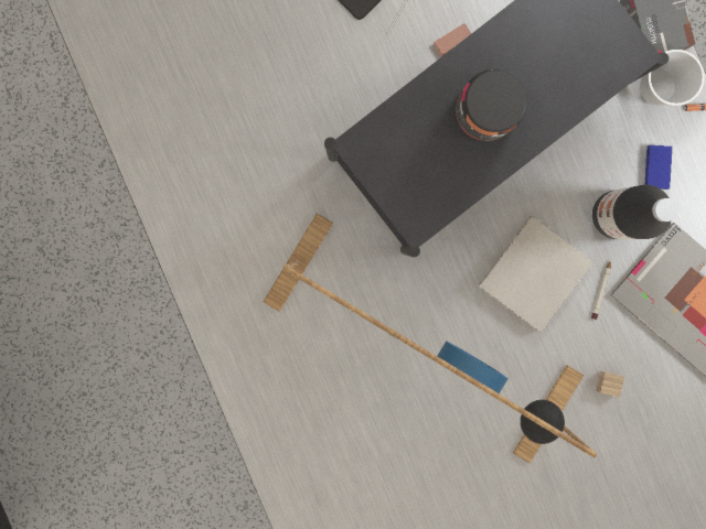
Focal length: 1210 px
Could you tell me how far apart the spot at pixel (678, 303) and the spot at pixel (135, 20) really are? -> 0.94 metres
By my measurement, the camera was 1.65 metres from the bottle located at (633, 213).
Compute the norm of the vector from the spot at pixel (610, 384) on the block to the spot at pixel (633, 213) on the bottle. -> 0.32 metres
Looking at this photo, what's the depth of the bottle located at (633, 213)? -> 1.65 metres
